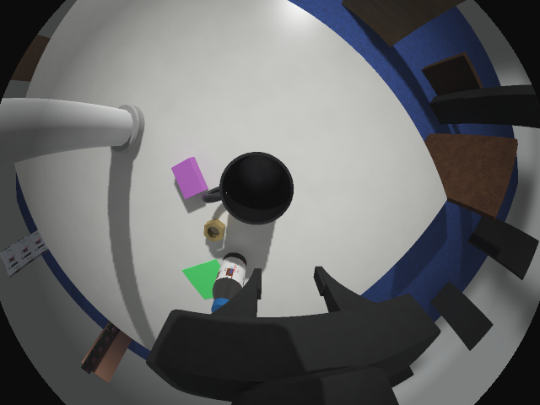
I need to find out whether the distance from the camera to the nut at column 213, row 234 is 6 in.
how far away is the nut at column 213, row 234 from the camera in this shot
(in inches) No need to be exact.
It's roughly 11 in from the lens.
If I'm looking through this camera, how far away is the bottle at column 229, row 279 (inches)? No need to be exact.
It's roughly 9 in from the lens.
